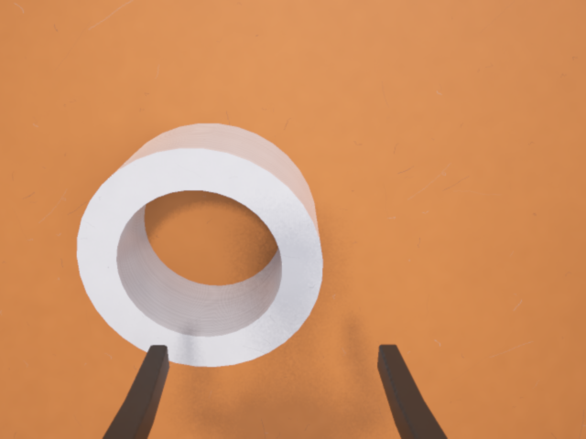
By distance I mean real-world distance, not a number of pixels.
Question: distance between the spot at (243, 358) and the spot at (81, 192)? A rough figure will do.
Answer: 0.12 m

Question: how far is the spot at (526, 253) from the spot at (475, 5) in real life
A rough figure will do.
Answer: 0.13 m

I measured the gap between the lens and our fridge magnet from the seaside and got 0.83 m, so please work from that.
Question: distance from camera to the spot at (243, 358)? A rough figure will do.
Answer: 0.24 m

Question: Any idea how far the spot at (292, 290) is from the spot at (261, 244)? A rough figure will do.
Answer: 0.05 m

